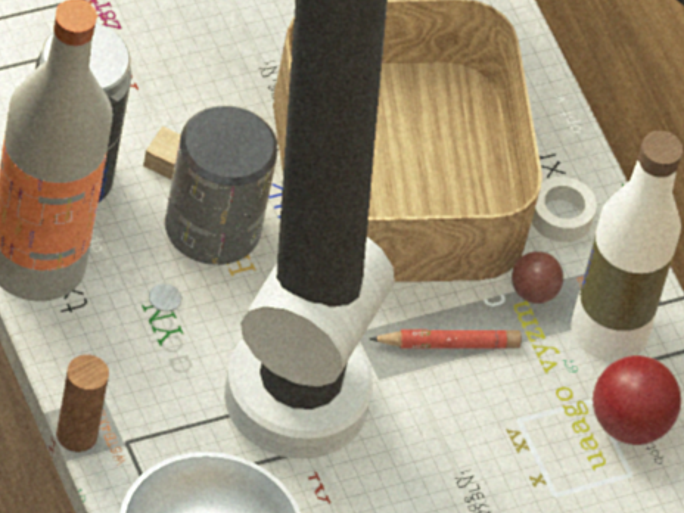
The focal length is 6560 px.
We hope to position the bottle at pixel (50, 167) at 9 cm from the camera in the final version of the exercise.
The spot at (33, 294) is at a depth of 490 cm.
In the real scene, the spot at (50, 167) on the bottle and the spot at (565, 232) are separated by 44 cm, point to point.
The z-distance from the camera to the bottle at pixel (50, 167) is 477 cm.
